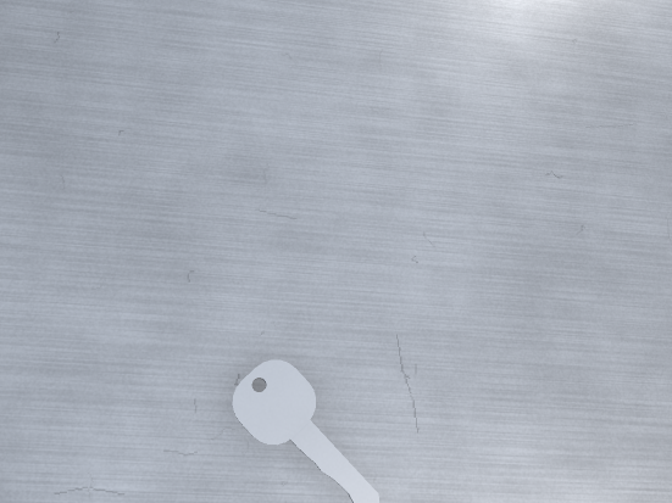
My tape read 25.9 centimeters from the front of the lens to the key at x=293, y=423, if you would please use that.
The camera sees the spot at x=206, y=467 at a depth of 25.6 centimeters.
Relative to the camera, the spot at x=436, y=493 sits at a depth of 26.4 centimeters.
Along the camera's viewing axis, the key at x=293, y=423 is 25.9 centimeters out.
